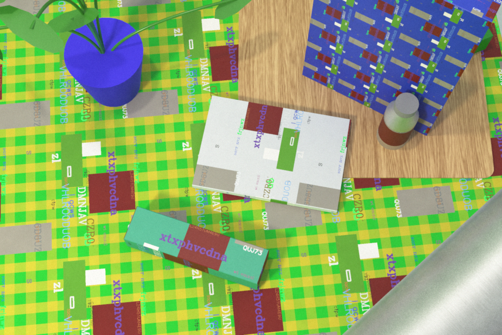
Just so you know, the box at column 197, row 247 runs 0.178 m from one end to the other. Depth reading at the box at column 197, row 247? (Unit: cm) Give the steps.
Physical size ≈ 17.8 cm (from the question)
Edge pixels: (129, 225), (263, 270)
Size in pixels = √((263 − 129)² + (270 − 225)²) = 141 px
Focal length ≈ 780 px
Distance = focal length × physical size / size in pixels = 780 × 17.8 / 141 = 98.5 cm
